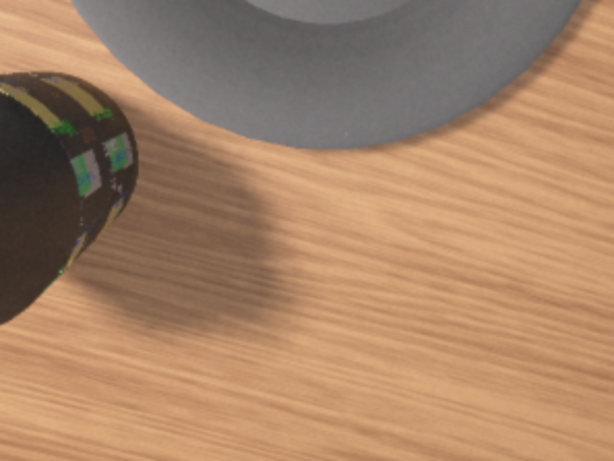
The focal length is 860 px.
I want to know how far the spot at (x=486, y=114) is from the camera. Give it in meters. Approximately 0.339 m.
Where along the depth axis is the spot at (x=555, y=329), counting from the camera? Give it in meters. Approximately 0.358 m.
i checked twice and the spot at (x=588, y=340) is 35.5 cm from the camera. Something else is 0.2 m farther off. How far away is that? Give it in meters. 0.555 m.
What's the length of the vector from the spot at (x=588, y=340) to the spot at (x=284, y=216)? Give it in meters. Approximately 0.138 m.
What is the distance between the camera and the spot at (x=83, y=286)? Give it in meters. Approximately 0.343 m.
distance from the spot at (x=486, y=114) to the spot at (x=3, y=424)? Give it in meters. Approximately 0.233 m.
